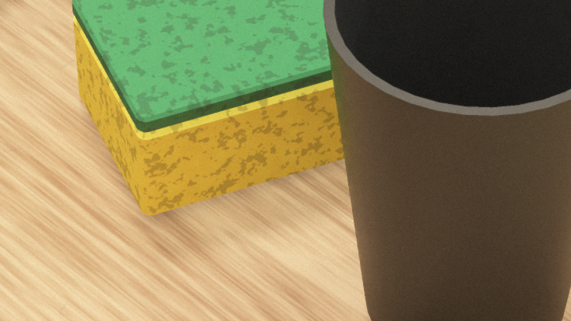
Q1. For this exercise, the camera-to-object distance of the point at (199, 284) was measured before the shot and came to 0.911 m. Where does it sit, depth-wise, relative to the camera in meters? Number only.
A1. 0.911

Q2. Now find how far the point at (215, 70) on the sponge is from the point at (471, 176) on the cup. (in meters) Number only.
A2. 0.134

